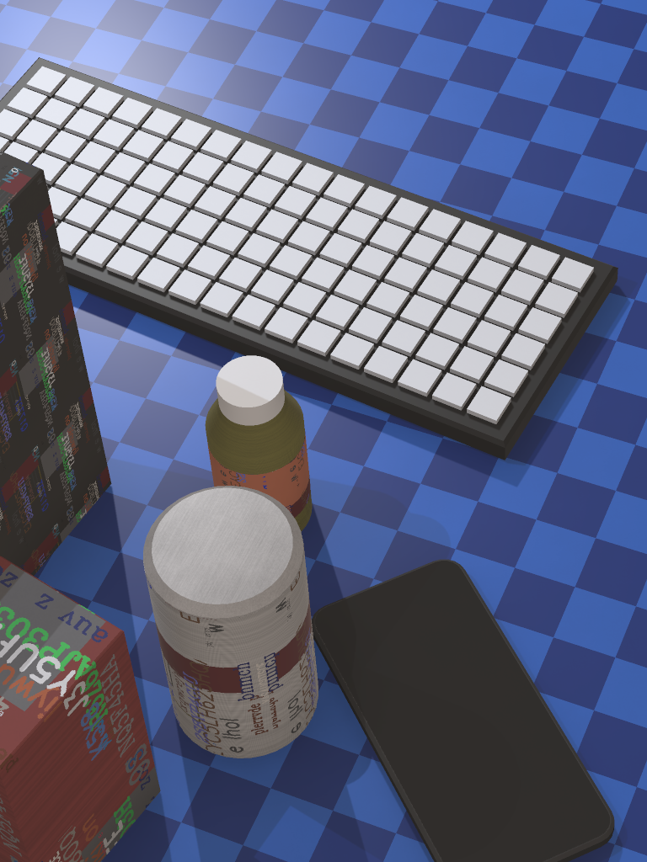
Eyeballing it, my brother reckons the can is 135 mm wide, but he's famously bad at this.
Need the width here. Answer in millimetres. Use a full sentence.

Measured across, the can comes to 64mm.

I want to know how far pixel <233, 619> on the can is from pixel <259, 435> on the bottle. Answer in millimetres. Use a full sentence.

As the crow flies, pixel <233, 619> on the can to pixel <259, 435> on the bottle is 127mm.

